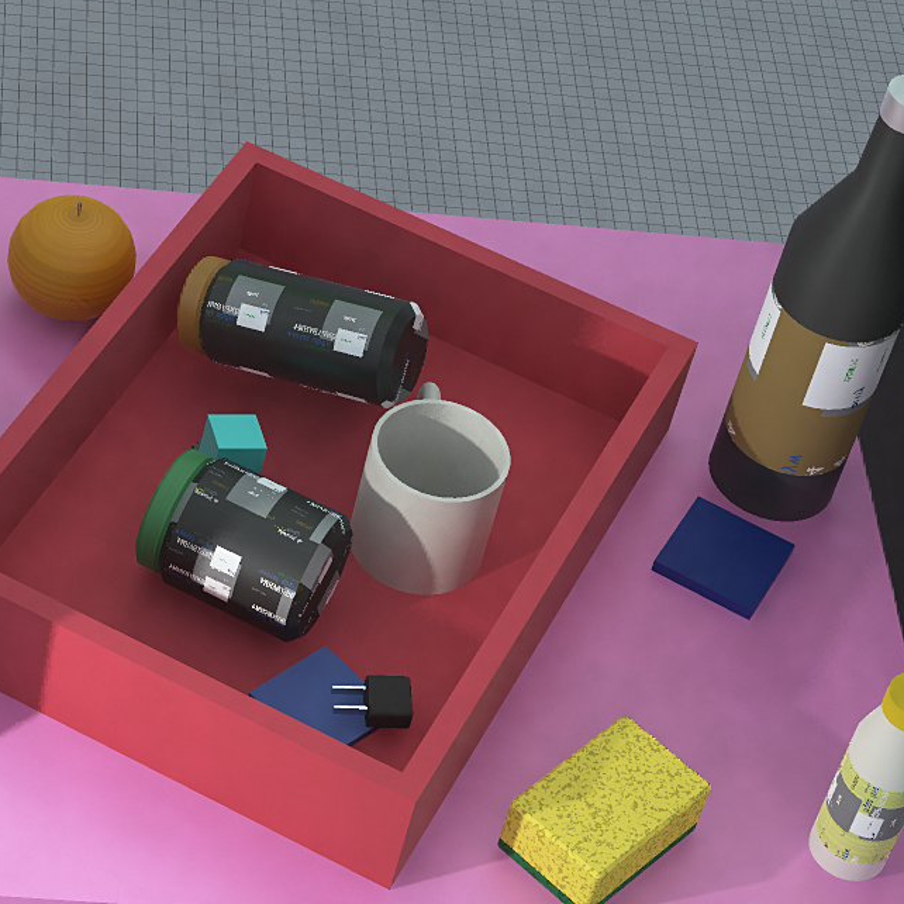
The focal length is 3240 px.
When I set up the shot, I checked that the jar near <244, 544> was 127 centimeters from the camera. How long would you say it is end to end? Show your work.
Depth ≈ 127.0 cm (from the question)
Edge pixels: (151, 498), (334, 588)
Size in the image = sqrt((334 - 151)^2 + (588 - 498)^2) = 204 px
Real size = depth * size in the image / focal length = 127.0 * 204 / 3240 = 8.0 cm
